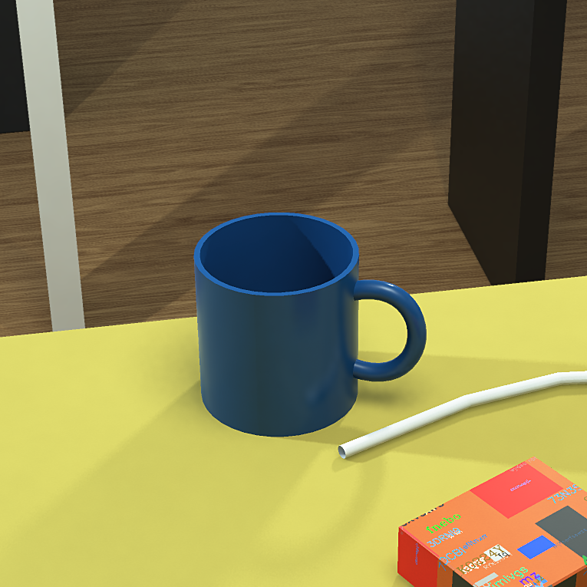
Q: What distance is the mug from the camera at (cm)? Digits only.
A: 79.2
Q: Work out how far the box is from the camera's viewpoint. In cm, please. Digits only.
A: 71
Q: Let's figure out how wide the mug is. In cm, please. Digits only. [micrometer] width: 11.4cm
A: 11.4
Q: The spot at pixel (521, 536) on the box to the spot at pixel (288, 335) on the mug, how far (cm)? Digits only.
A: 15.7
